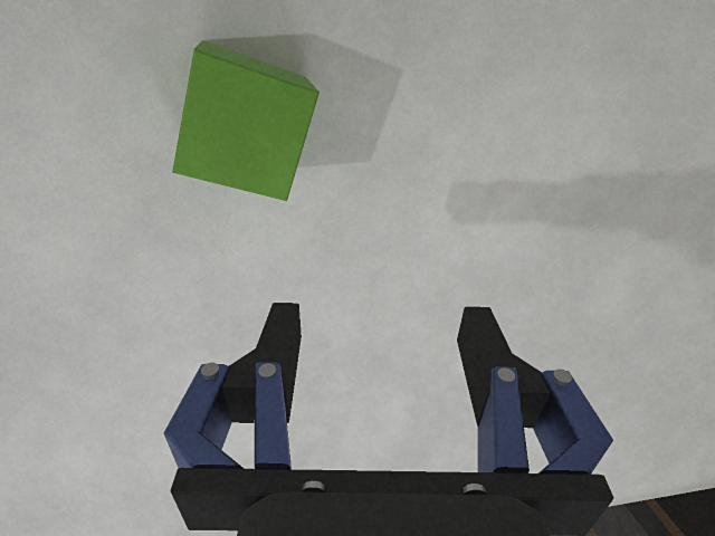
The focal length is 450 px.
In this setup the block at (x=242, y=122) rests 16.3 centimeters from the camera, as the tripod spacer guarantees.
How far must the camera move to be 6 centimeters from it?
10.3 centimeters.

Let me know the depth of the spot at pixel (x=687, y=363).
About 37.5 centimeters.

